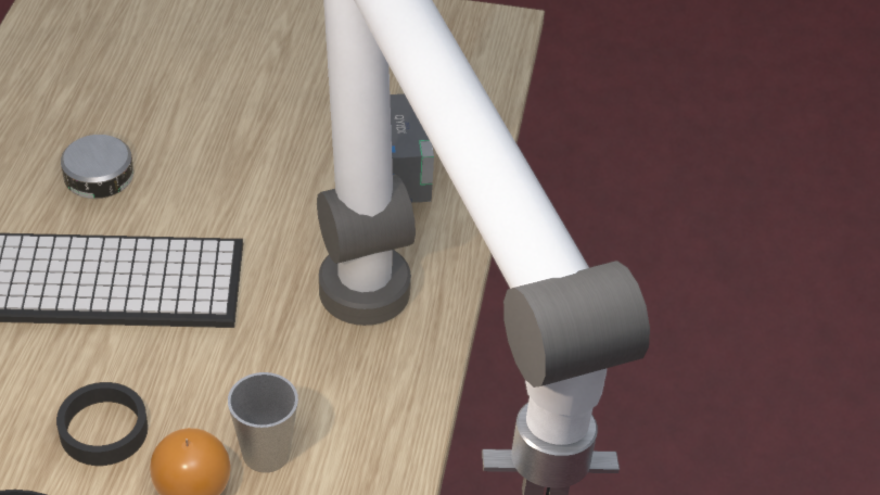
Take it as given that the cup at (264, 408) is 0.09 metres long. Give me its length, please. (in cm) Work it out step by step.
True span ≈ 9.0 cm, as given
So the length is 9.0 cm.
